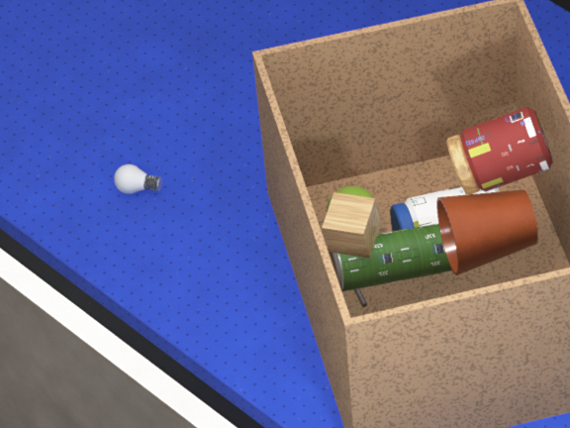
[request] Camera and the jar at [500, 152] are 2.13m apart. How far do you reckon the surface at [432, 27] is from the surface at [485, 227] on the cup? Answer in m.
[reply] 0.2
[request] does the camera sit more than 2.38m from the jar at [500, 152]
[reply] No
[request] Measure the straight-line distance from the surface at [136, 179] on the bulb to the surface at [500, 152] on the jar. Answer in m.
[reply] 0.37
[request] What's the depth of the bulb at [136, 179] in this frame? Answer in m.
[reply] 2.35
